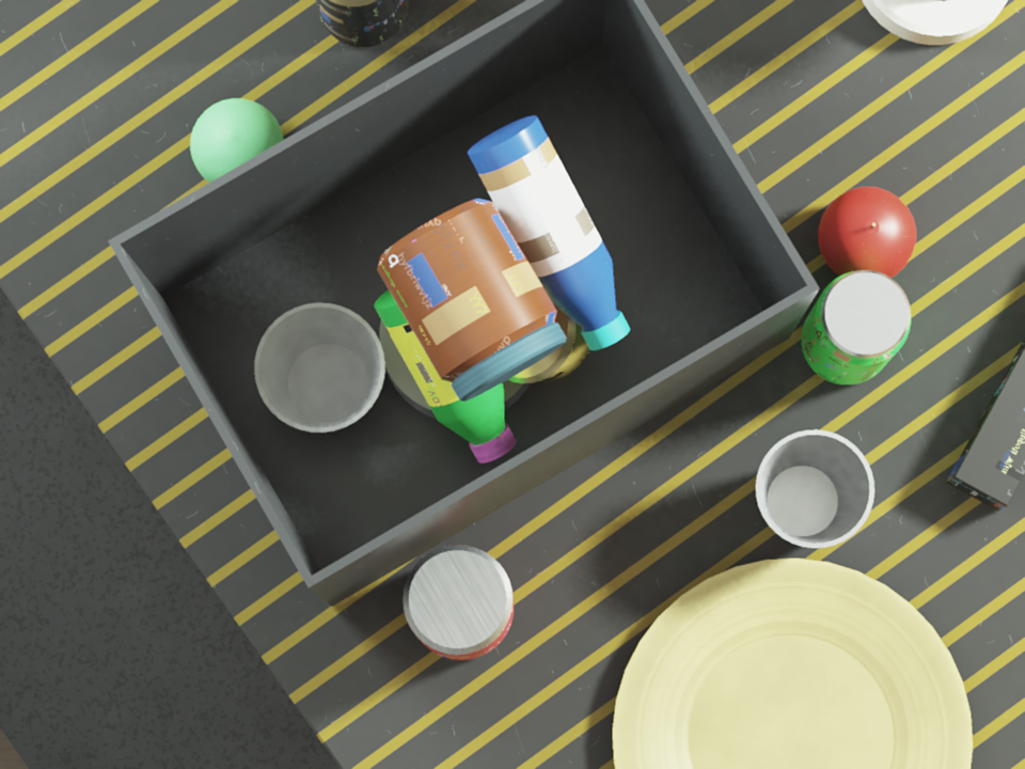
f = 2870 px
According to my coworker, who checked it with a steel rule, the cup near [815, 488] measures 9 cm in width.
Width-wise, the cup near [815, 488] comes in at 9 cm.
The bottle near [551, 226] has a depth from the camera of 207 cm.
